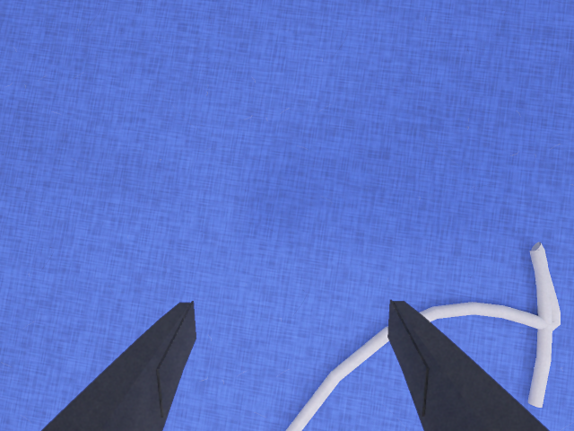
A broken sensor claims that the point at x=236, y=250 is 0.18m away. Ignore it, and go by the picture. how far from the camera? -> Along the camera's viewing axis, the point at x=236, y=250 is 0.229m out.
